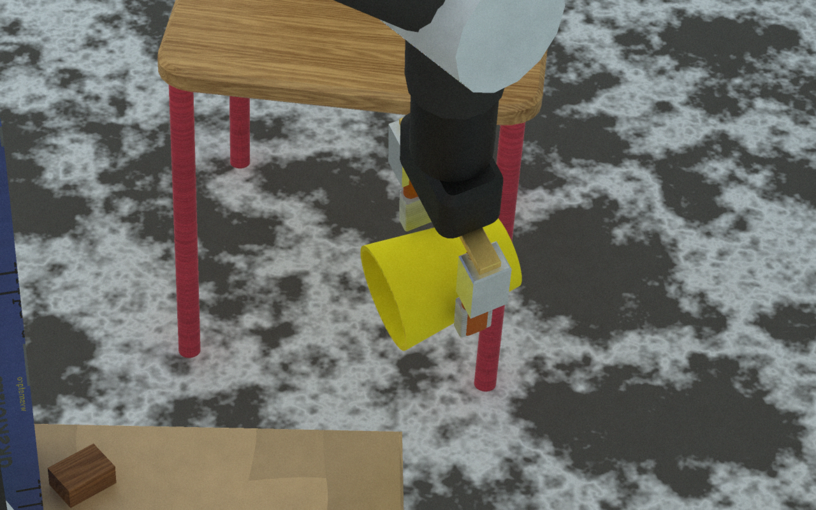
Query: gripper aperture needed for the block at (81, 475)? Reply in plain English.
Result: Probably around 36 millimeters.
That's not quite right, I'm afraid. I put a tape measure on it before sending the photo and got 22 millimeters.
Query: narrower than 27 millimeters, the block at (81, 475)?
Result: yep
